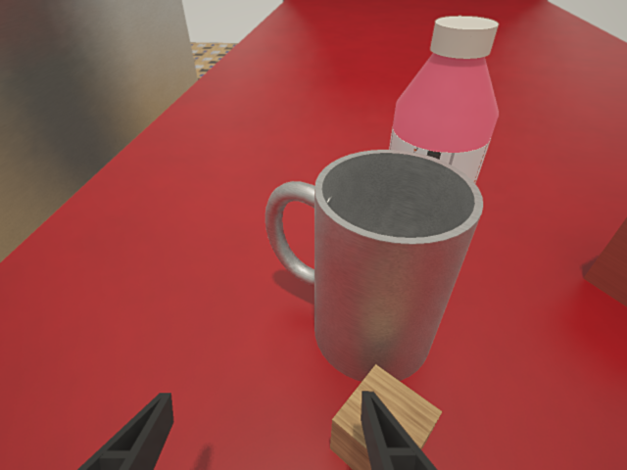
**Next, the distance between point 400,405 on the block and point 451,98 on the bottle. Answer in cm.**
15.2 cm

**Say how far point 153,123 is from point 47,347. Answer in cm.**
30.7 cm

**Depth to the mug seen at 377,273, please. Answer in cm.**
14.1 cm

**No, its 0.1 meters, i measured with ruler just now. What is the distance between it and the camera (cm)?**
10 cm

